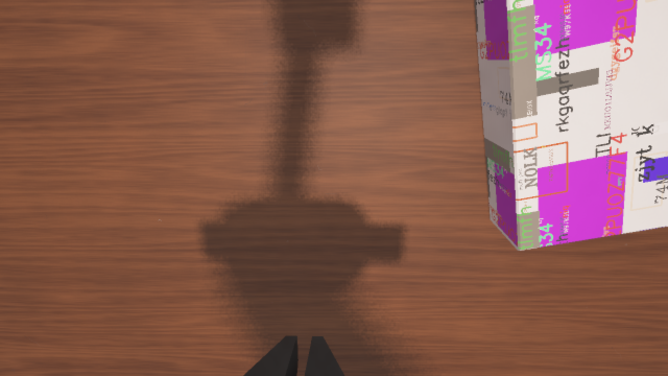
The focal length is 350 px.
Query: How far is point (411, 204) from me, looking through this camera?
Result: Approx. 19.5cm
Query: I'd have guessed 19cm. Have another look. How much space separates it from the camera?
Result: Approx. 19.5cm
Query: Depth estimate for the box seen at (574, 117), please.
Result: Approx. 14.2cm
